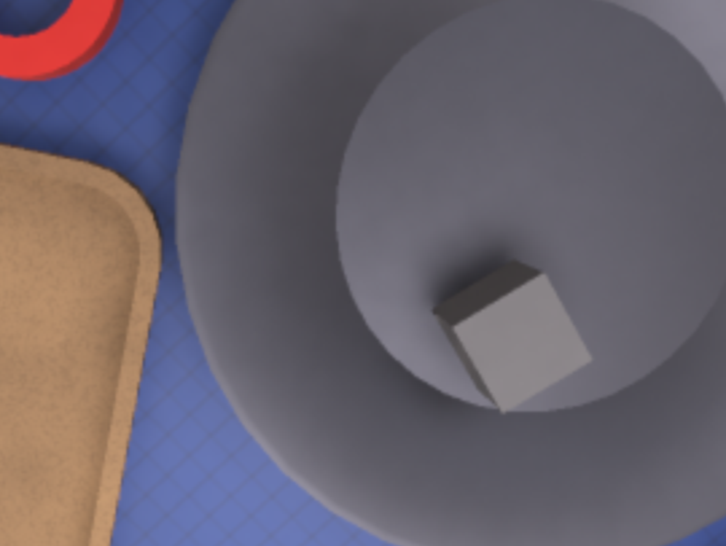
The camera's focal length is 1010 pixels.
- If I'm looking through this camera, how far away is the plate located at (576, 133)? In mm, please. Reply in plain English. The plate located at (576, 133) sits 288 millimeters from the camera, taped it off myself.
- The depth is 288 millimeters.
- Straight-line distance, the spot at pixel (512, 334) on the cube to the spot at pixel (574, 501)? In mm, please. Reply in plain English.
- It comes to 61 millimeters.
